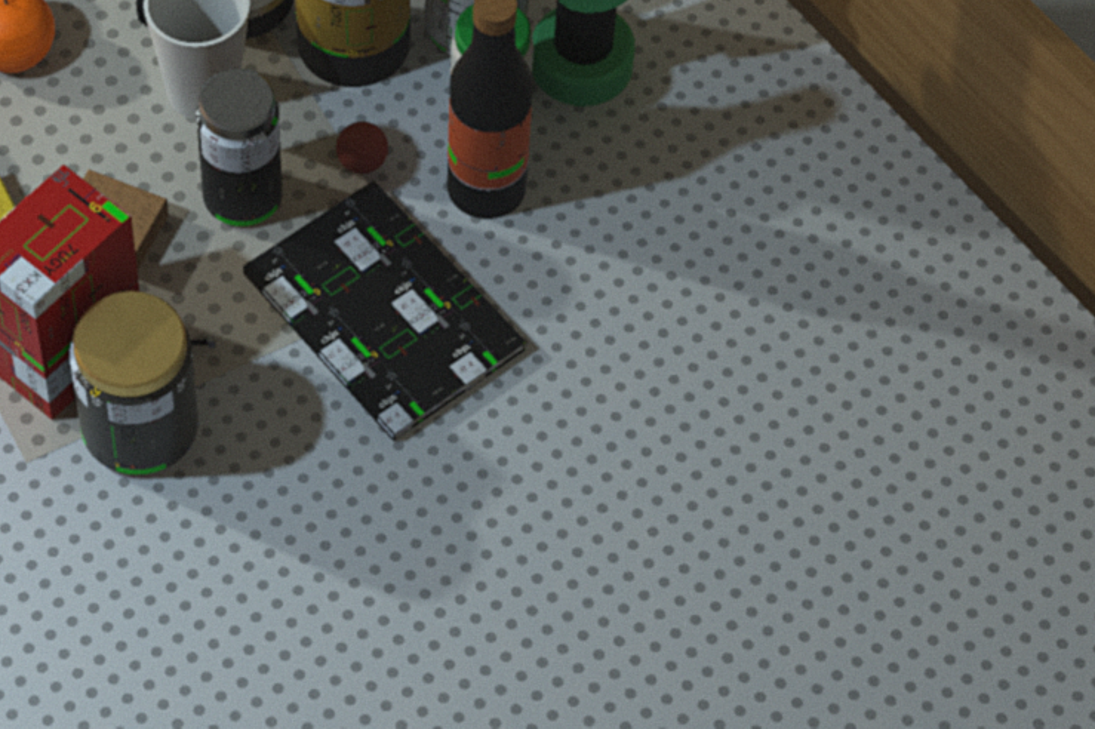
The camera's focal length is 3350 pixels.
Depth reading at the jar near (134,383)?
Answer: 2.28 metres
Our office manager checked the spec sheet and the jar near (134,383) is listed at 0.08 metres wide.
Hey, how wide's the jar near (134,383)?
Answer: 0.08 metres
